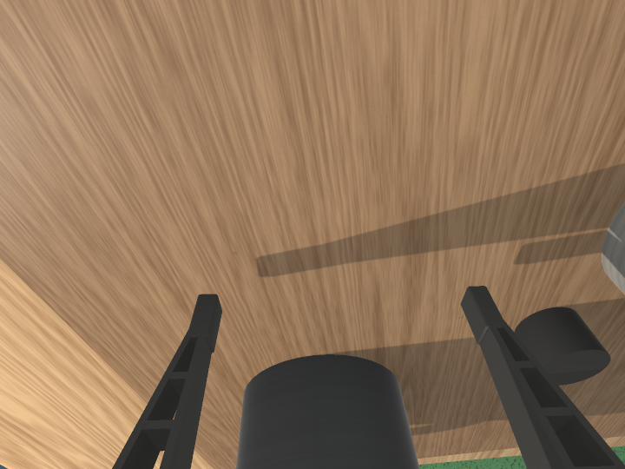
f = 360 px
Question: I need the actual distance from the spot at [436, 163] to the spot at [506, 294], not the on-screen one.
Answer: about 70mm

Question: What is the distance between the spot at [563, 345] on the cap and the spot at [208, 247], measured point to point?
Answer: about 134mm

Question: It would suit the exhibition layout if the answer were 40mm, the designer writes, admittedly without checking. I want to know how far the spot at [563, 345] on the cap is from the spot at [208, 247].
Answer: about 134mm

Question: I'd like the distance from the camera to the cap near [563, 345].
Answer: about 132mm

